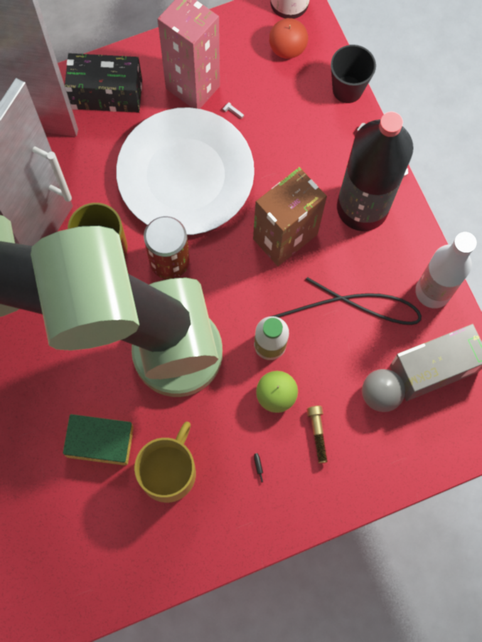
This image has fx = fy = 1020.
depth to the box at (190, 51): 156.6 cm.
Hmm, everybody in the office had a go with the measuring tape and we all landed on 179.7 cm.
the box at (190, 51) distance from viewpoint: 179.7 cm.
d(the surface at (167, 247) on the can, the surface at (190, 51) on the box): 35 cm.
